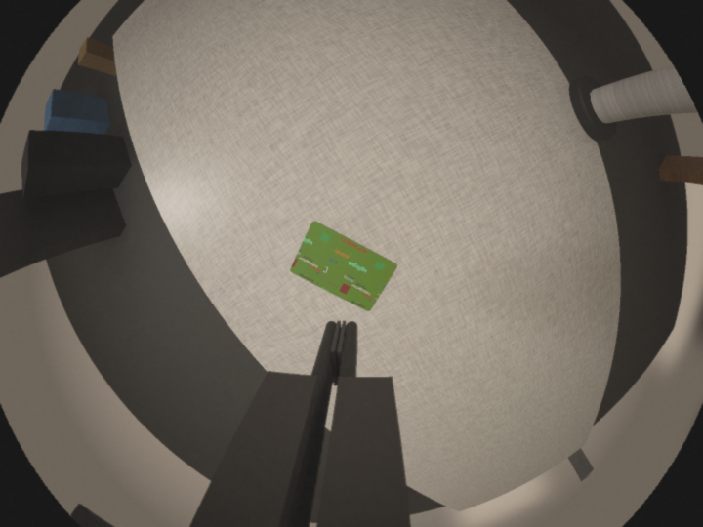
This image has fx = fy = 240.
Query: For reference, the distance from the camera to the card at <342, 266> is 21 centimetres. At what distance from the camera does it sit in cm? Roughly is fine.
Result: 21
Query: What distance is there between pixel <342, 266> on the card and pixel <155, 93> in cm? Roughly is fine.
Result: 33
